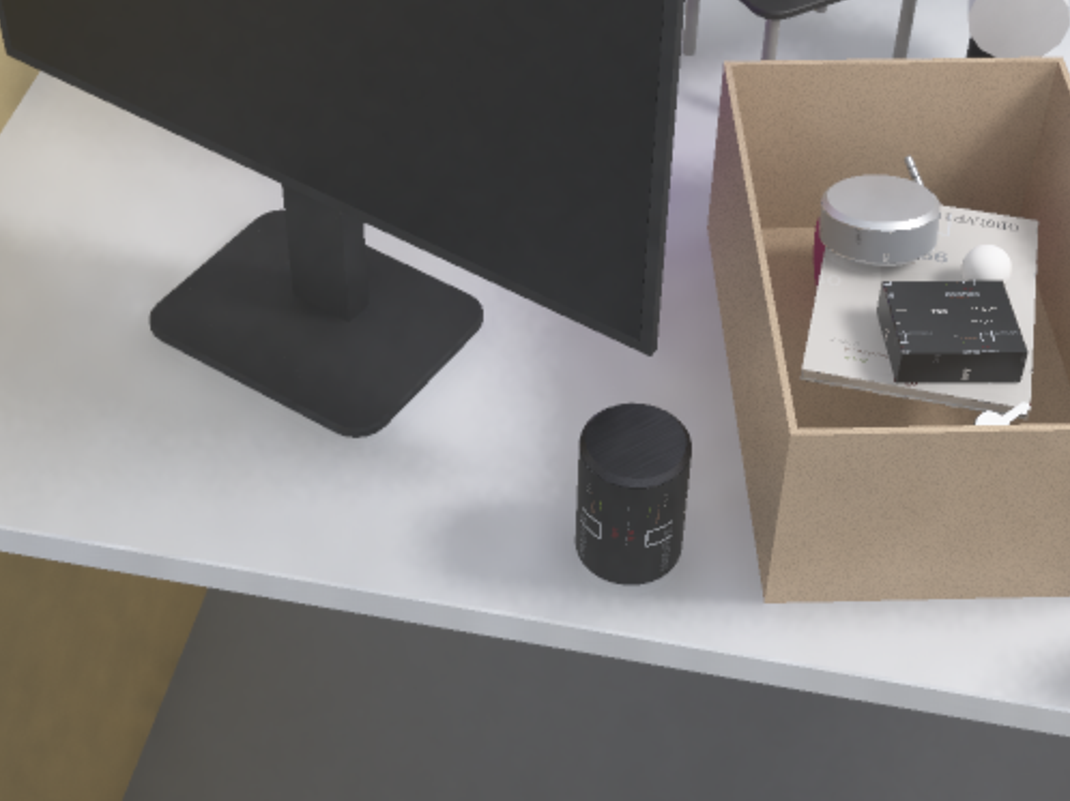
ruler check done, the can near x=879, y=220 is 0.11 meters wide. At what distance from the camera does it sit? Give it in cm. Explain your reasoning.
Actual size ≈ 11.0 cm (from the question)
Endpoints: (822, 216), (938, 225)
Apparent size = √((938 − 822)² + (225 − 216)²) = 116 px
Focal length ≈ 1920 px
Depth = focal length × actual size ÷ apparent size = 1920 × 11.0 ÷ 116 = 182.1 cm
